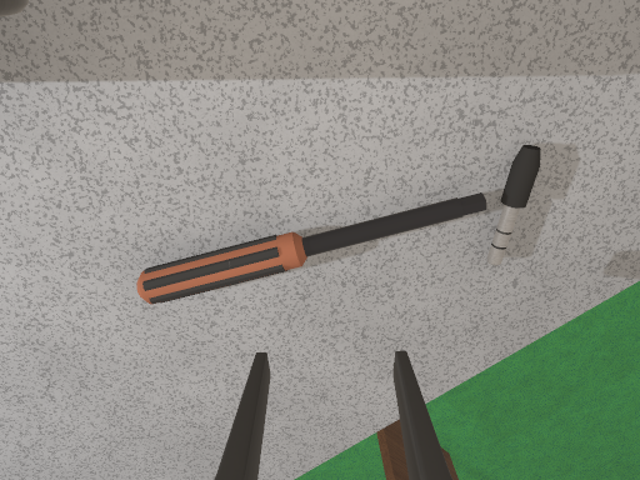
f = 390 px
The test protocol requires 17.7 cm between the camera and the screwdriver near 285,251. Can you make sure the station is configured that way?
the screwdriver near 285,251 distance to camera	15.7 cm
